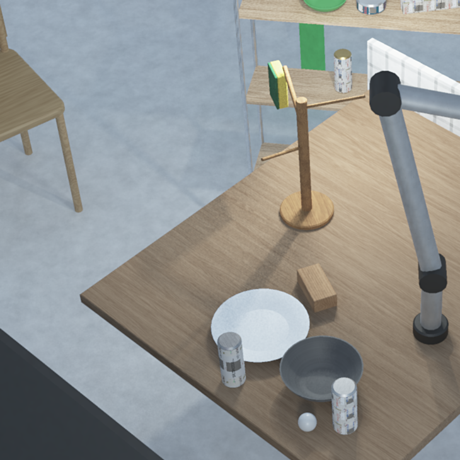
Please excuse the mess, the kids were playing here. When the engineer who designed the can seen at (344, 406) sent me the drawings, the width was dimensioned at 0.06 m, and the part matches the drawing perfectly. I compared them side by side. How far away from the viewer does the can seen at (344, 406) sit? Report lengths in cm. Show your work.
True span = 6.0 cm (from the question)
Endpoints: (332, 406), (356, 406)
Apparent span = 356 - 332 = 24 px
Focal length ~ 1400 px
Depth = focal length * true span / apparent span = 1400 * 6.0 / 24 = 350.0 cm
